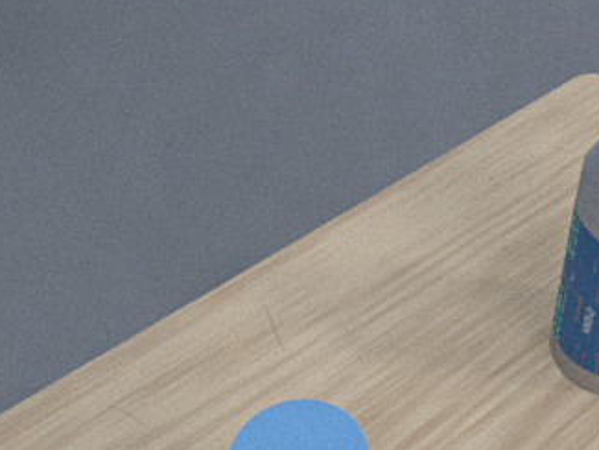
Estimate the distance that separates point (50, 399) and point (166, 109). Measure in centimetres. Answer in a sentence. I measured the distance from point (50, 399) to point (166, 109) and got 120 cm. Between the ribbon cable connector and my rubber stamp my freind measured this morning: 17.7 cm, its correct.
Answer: A straight line from point (50, 399) to point (166, 109) would be 120 cm long.
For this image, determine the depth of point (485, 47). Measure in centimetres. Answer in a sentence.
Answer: The range from the camera to point (485, 47) is 165.8 cm.
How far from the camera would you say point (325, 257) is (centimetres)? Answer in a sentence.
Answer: The depth of point (325, 257) is 48.7 cm.
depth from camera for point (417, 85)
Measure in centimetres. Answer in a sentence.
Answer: Measured from the camera, point (417, 85) is 159.7 cm away.
